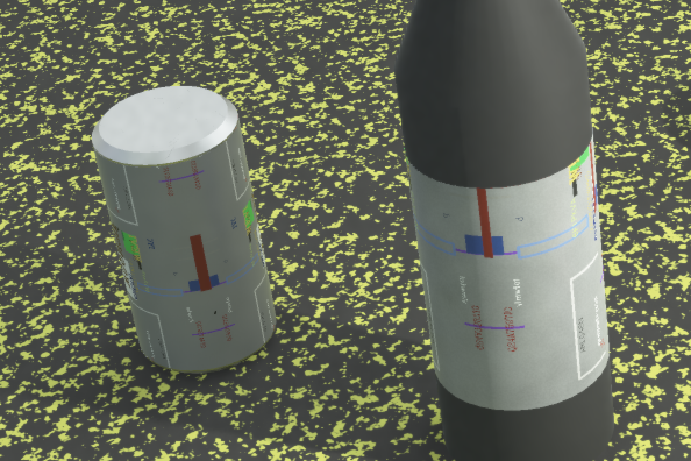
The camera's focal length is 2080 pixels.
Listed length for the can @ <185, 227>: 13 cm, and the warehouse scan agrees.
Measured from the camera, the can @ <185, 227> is 91 cm away.
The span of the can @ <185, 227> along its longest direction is 13 cm.
